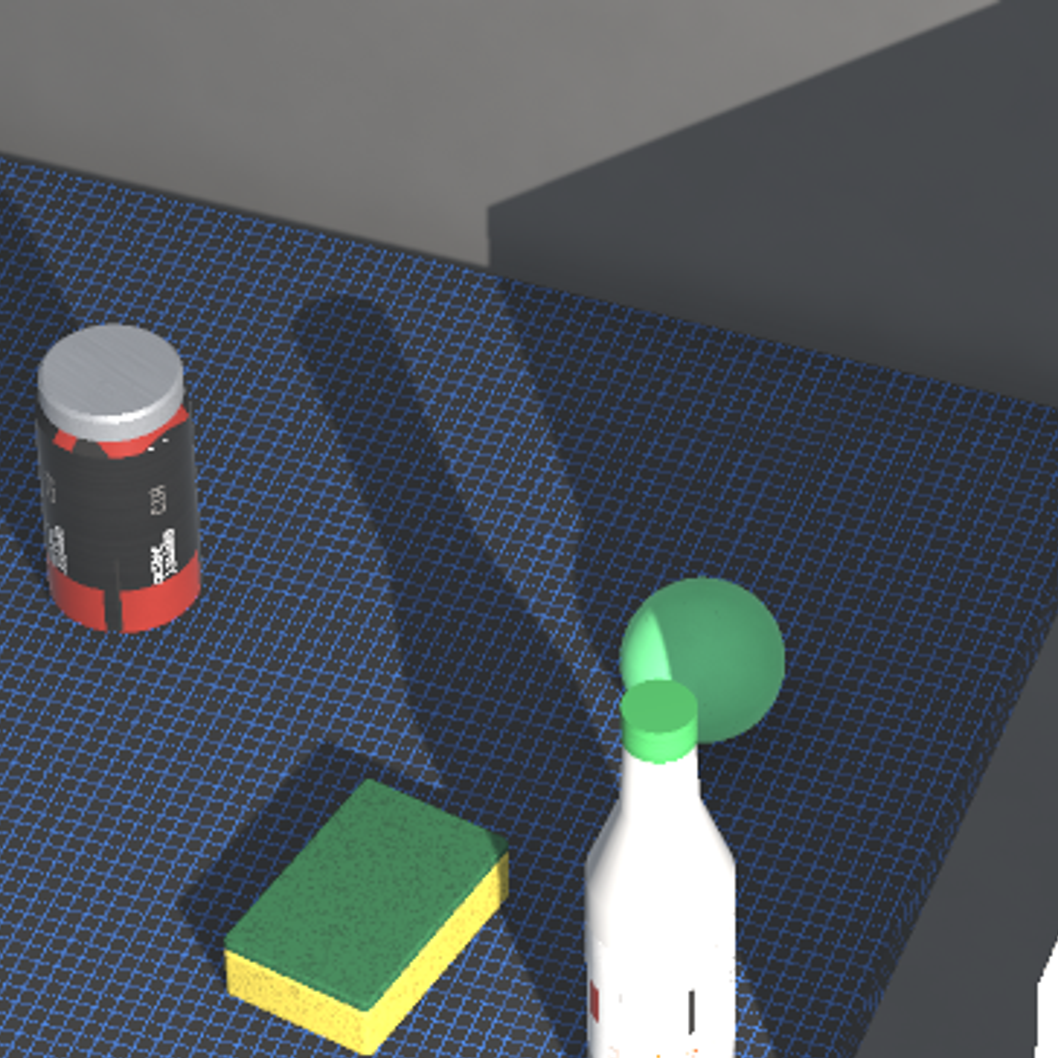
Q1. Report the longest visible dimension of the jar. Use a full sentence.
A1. The overall length of the jar works out to 0.14 metres.

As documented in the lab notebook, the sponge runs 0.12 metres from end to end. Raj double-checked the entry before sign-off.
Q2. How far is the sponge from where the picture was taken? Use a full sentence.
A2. In camera coordinates, the sponge has a depth of 3.24 metres.

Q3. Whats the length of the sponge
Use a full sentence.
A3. The overall length of the sponge works out to 0.12 metres.

